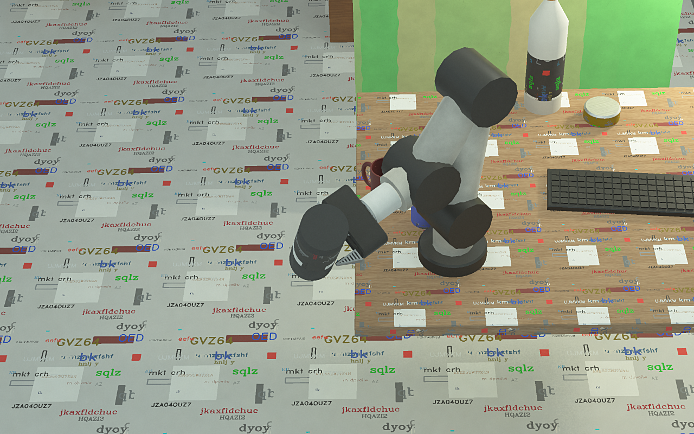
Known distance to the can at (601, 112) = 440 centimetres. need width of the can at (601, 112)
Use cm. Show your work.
Distance from the camera ≈ 440.0 cm (given)
Edge pixels: (583, 109), (619, 114)
Apparent span = sqrt((619 - 583)^2 + (114 - 109)^2) = 36 px
Focal length ≈ 1350 px
Actual span = distance from the camera * apparent span / focal length = 440.0 * 36 / 1350 = 11.7 cm
